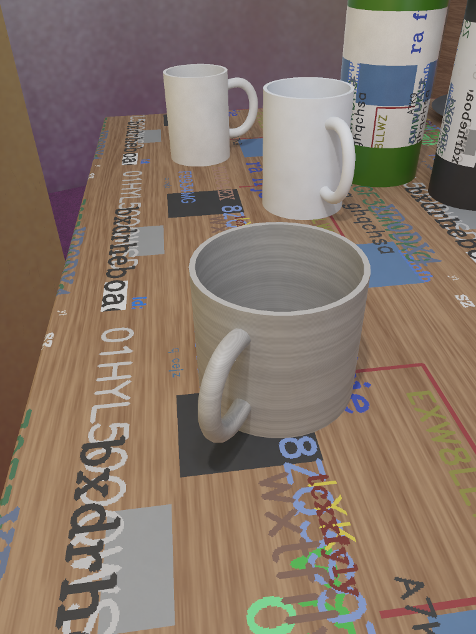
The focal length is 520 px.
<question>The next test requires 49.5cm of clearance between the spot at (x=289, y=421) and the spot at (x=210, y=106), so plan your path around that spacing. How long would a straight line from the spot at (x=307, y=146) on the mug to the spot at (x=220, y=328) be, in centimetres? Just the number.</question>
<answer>25</answer>
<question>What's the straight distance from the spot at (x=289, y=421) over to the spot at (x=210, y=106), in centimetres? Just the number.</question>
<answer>40.2</answer>
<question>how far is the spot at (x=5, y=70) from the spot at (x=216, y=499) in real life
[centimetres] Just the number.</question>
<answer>64.7</answer>
